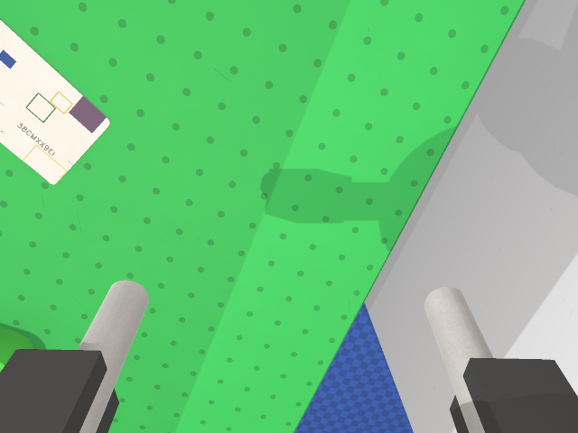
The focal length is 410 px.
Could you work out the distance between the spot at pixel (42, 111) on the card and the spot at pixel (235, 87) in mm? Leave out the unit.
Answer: 107
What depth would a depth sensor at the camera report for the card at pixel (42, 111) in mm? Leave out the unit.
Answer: 227
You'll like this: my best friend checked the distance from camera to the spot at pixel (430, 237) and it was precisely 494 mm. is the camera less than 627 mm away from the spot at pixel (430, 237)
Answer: yes
